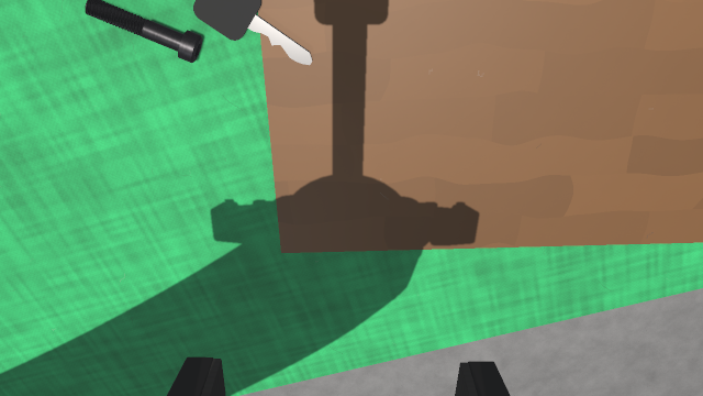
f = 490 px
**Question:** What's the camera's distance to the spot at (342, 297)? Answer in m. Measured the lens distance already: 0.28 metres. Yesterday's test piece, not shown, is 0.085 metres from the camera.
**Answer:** 0.28 metres.

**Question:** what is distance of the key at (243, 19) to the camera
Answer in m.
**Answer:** 0.205 metres.

